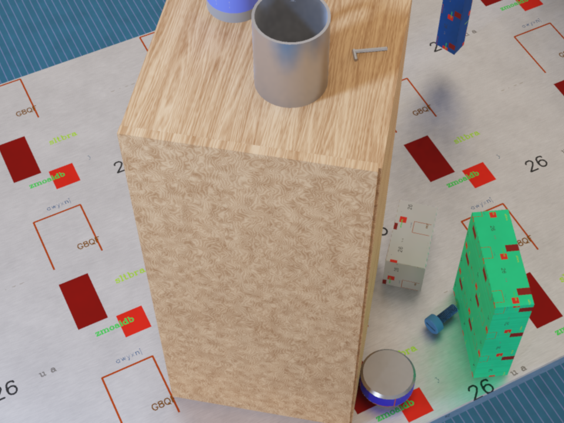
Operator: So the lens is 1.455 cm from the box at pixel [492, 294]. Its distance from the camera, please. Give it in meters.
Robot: That 1.455 cm doesn't fit this picture. I'd estimate 1.455 metres.
